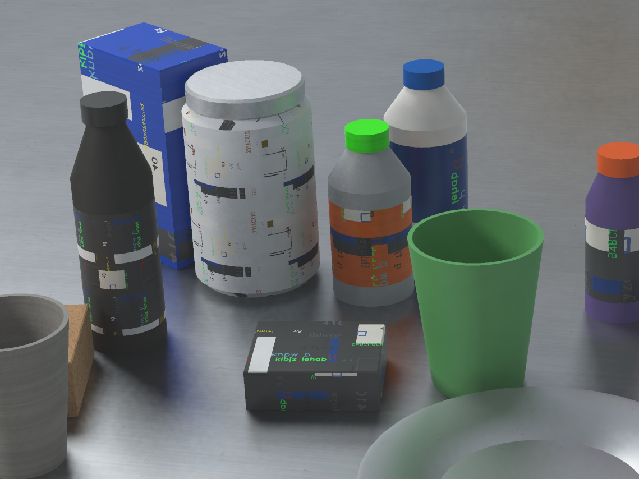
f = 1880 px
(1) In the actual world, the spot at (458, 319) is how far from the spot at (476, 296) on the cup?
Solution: about 0.8 inches
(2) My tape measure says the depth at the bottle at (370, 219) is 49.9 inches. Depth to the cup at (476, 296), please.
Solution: about 44.4 inches
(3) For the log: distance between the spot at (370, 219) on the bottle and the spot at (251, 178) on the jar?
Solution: about 3.4 inches
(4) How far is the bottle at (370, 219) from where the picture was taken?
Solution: 49.9 inches
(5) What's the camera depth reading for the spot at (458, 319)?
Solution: about 44.9 inches
